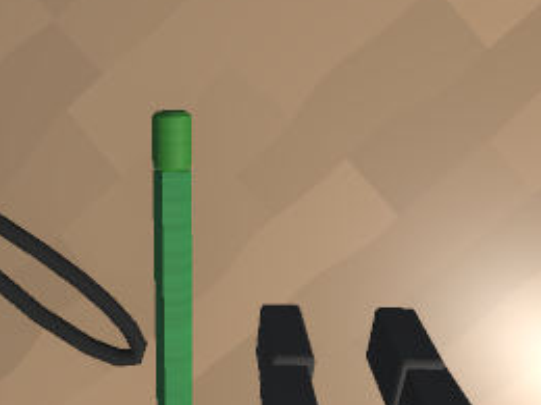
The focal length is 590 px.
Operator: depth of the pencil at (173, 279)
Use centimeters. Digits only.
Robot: 13.3
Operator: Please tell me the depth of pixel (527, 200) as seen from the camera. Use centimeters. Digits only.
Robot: 15.1
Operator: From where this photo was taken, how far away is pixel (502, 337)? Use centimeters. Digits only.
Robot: 15.8
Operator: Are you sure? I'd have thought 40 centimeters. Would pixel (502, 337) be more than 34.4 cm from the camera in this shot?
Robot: No.
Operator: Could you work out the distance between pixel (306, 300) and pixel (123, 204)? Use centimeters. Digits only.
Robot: 5
